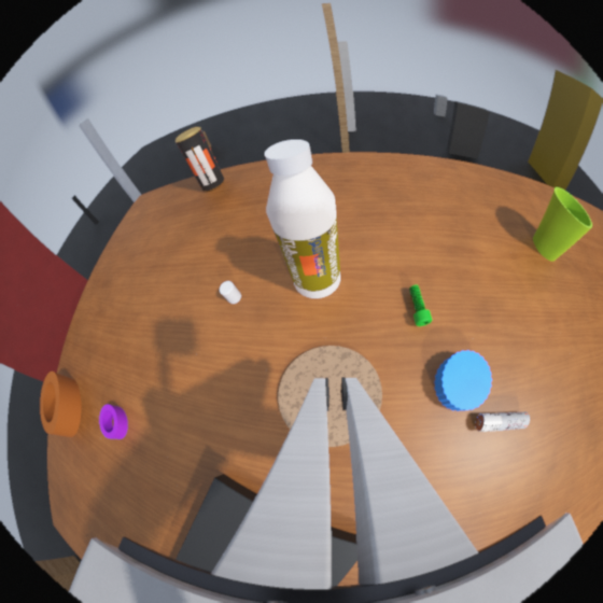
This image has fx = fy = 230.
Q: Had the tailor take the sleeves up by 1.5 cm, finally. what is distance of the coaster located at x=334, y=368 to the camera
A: 21.4 cm
